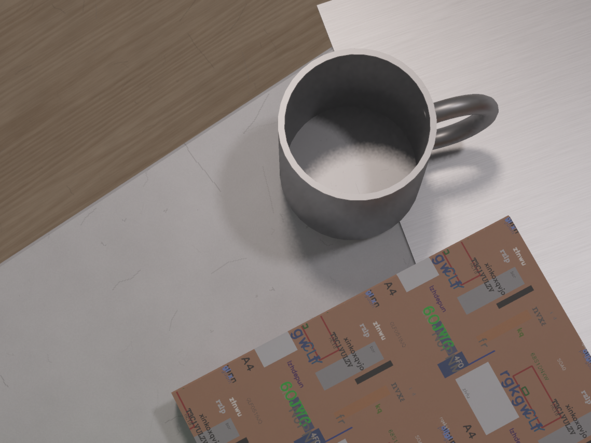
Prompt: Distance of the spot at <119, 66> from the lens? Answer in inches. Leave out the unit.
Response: 56.3

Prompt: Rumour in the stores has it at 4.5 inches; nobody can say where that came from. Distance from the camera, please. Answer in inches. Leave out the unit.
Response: 56.3

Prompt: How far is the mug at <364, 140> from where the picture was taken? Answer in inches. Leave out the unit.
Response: 30.3

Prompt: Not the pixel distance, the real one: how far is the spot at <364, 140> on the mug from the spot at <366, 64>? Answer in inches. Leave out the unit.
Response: 2.8

